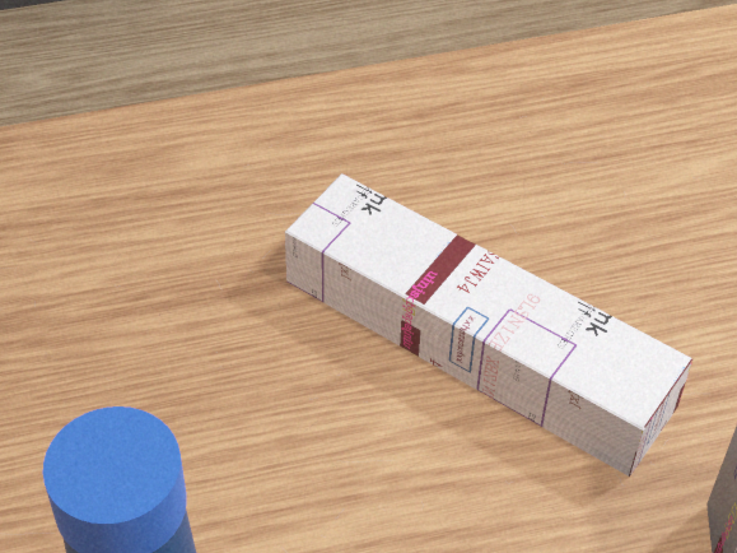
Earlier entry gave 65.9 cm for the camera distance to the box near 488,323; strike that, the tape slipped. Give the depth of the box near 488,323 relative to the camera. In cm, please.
67.9 cm
